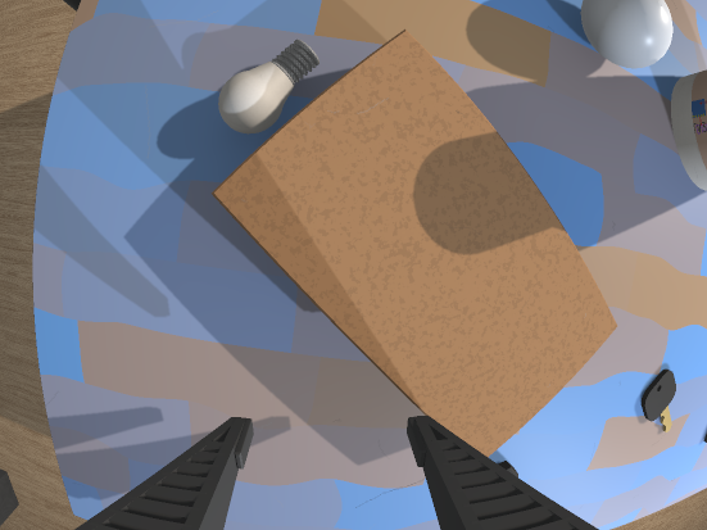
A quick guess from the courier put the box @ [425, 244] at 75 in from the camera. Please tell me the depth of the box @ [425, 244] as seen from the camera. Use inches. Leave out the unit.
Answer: 4.1
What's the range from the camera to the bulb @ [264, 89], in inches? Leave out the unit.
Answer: 3.9
